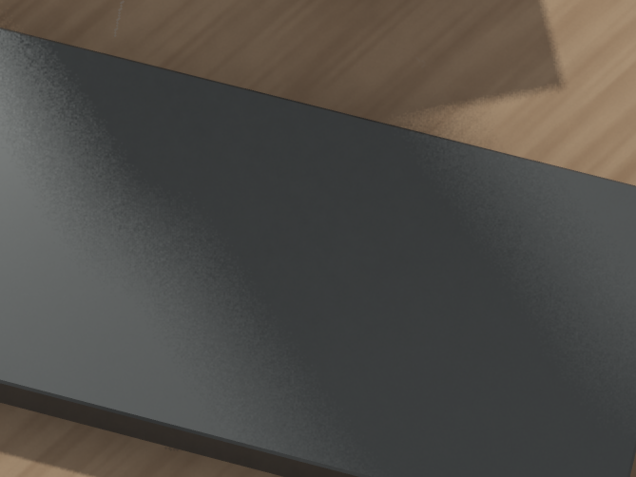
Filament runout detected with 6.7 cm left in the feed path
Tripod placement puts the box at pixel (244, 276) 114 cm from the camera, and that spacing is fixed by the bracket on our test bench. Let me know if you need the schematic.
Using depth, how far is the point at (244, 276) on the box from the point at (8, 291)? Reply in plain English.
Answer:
Straight line: 9.4 cm.
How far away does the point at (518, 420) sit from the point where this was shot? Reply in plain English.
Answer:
112.1 cm.
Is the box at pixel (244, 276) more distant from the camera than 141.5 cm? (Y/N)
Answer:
N
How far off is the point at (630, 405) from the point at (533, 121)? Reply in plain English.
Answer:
I get 14 cm.
